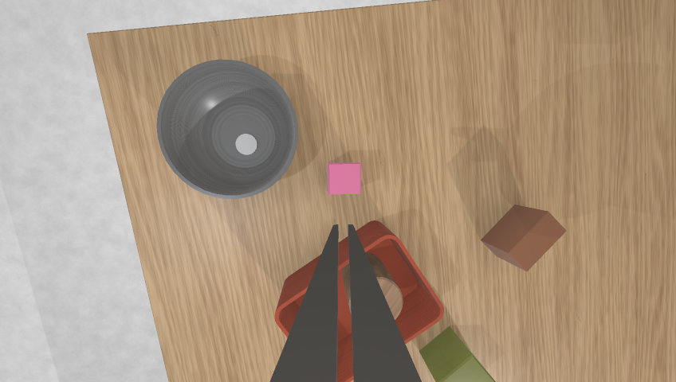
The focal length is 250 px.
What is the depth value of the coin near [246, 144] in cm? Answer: 23.5 cm
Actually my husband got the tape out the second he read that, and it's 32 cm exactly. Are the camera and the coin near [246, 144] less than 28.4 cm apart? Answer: no
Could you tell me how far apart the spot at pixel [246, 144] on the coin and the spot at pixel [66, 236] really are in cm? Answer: 177.9 cm
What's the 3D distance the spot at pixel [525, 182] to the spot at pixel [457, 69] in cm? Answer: 19.2 cm
